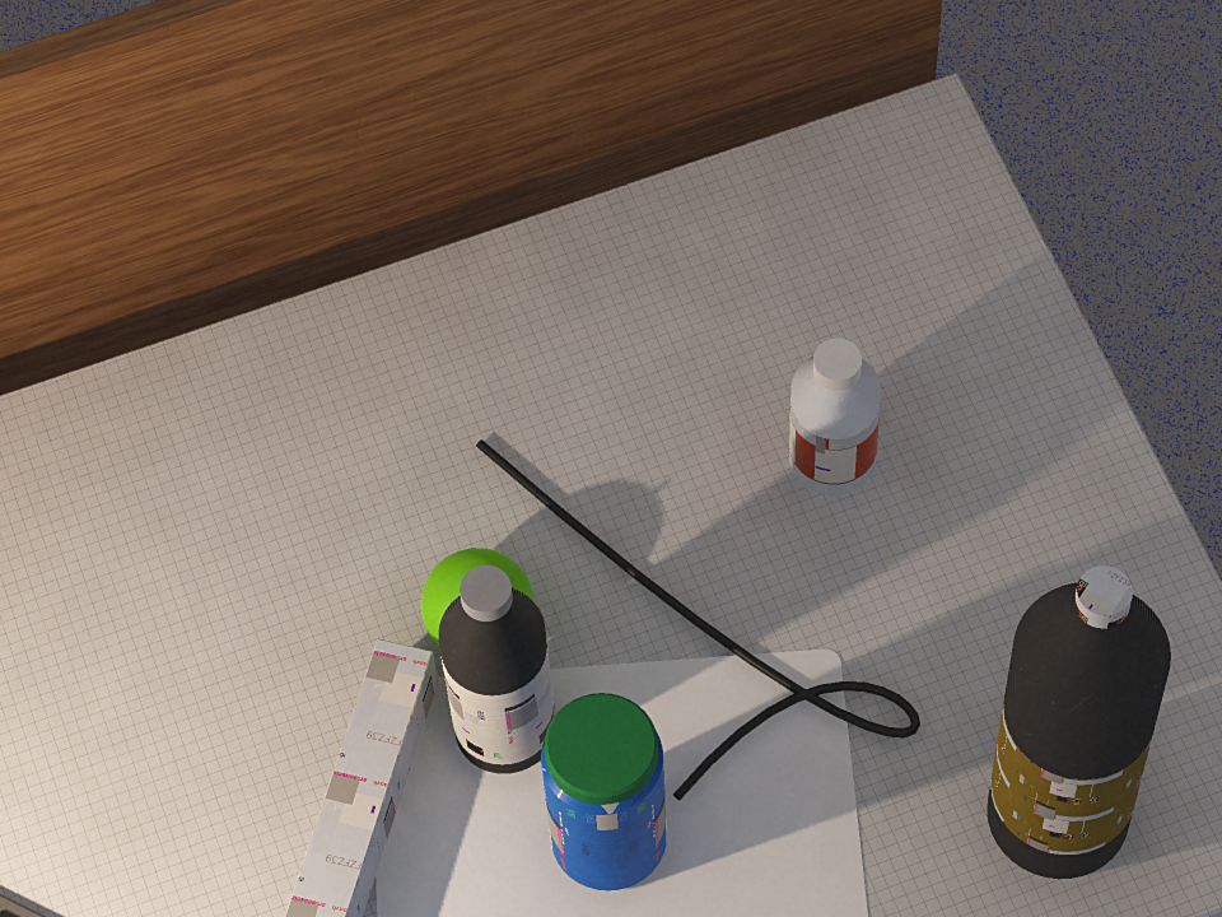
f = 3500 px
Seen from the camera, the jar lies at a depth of 202 cm.
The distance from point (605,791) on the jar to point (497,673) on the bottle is 10 cm.
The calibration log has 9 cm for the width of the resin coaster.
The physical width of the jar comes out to 7 cm.
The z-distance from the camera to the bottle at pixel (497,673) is 206 cm.
